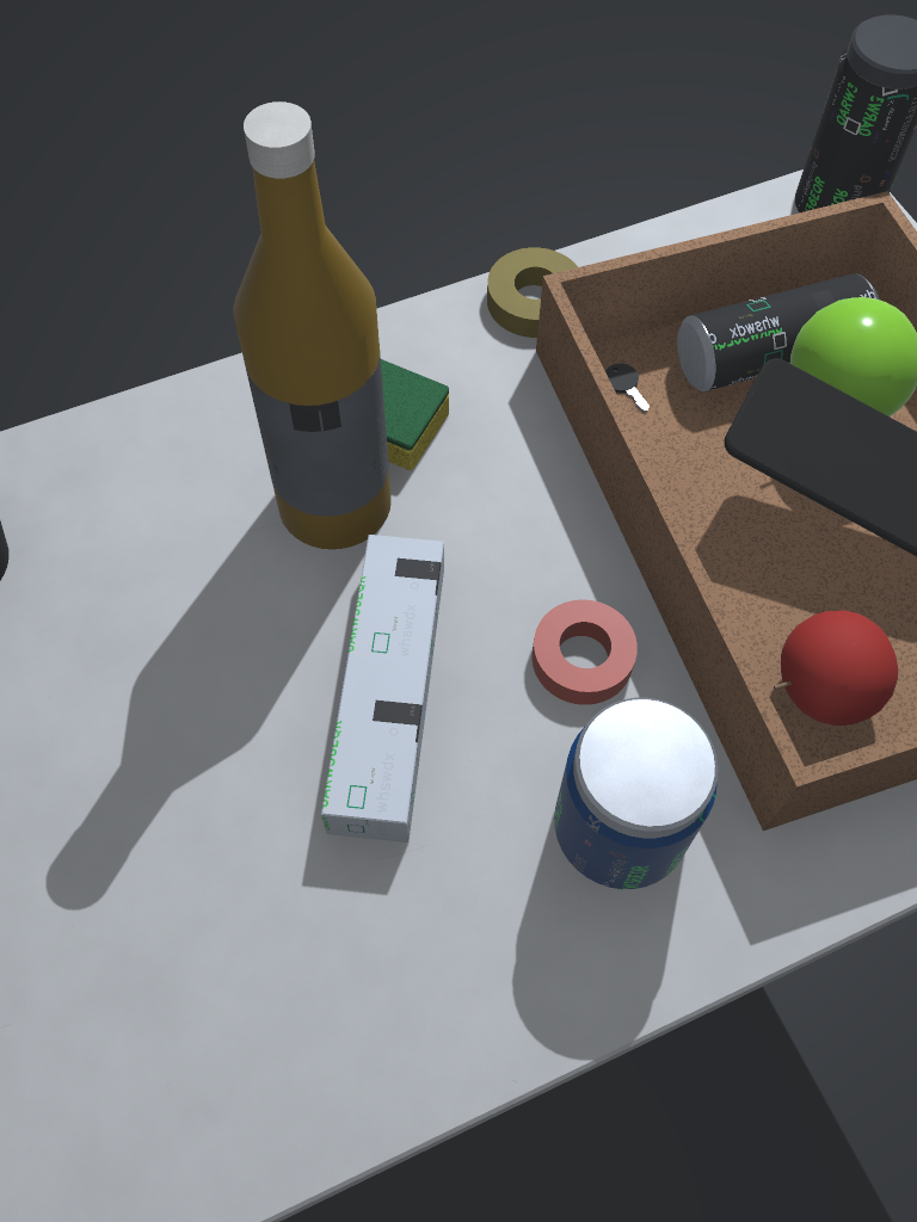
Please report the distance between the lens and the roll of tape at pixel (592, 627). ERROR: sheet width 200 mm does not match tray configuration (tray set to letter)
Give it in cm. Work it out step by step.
True span ≈ 6.1 cm
Edges: (534, 639), (633, 664)
Span in pixels = √((633 - 534)² + (664 - 639)²) = 102 px
Focal length ≈ 1170 px
Distance = focal length · true span / span in pixels = 1170 · 6.1 / 102 = 70.0 cm
